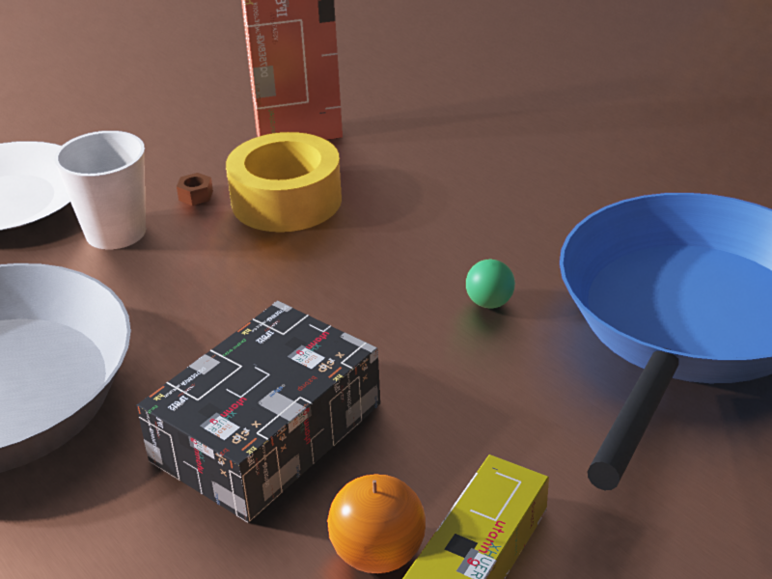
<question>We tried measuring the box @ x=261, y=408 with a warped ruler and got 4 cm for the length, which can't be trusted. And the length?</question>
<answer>approx. 16.6 cm</answer>
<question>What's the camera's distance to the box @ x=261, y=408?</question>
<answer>approx. 82.1 cm</answer>
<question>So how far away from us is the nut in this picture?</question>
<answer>approx. 114.7 cm</answer>
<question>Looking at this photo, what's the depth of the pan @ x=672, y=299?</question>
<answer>approx. 99.7 cm</answer>
